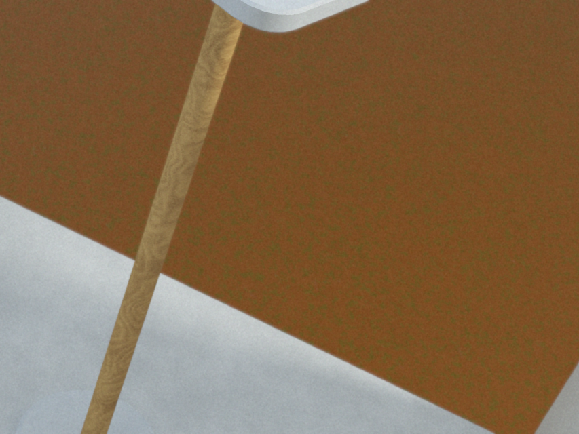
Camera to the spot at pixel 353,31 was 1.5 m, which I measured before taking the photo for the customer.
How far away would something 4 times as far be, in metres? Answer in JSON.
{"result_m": 6}
